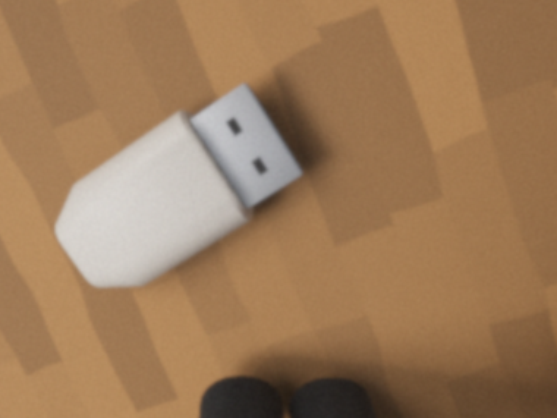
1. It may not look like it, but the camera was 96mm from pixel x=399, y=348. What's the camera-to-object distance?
96mm
